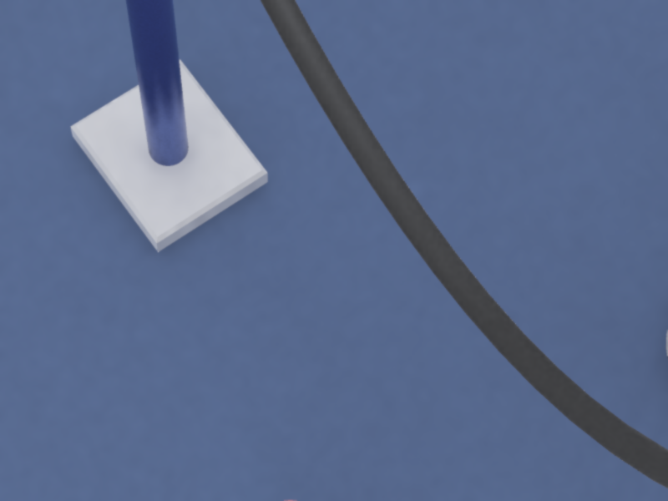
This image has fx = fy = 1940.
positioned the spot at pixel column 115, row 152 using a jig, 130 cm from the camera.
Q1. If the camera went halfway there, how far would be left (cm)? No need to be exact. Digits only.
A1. 65

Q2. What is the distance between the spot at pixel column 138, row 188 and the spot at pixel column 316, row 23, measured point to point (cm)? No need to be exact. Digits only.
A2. 18

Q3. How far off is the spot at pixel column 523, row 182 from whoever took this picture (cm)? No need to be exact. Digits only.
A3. 132

